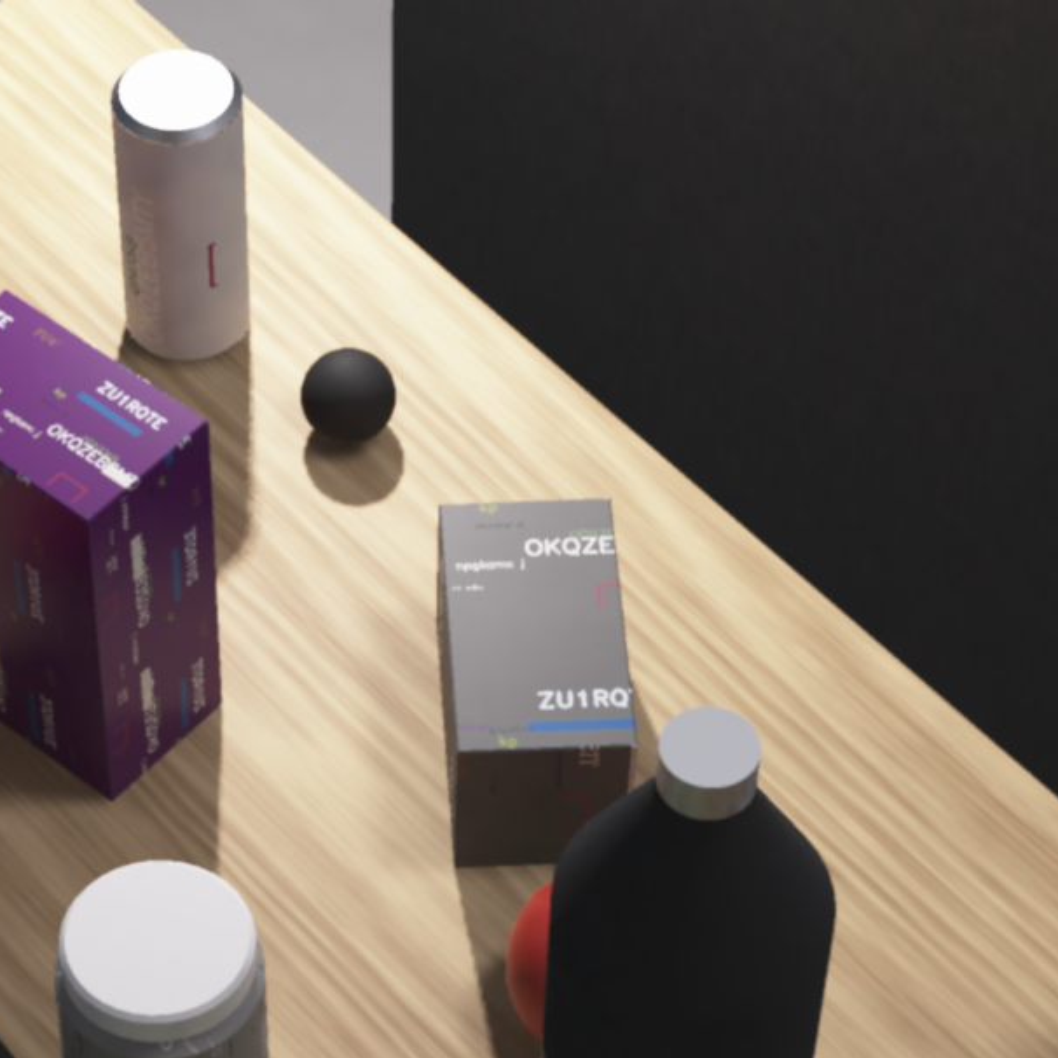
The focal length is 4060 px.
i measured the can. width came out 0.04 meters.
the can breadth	0.04 meters
